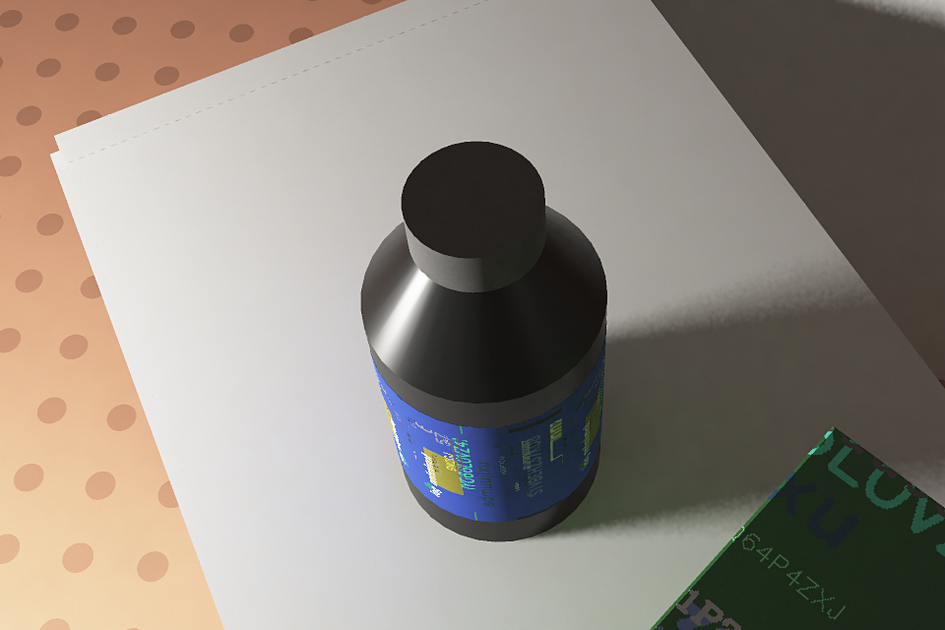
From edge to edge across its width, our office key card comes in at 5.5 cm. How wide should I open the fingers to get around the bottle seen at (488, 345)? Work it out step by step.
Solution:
Distance: about 29.4 cm
Edge pixels: (366, 337), (604, 345)
Size in the image = sqrt((604 - 366)^2 + (345 - 337)^2) = 238 px
Focal length: about 1280 px
Real size = distance * size in the image / focal length = 29.4 * 238 / 1280 = 5.5 cm
